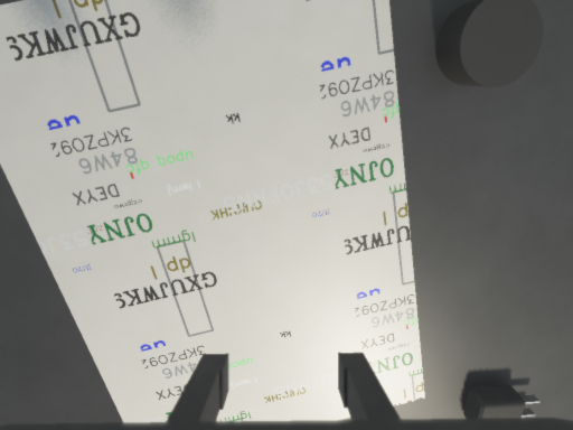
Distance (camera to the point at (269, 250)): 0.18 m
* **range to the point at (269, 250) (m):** 0.18
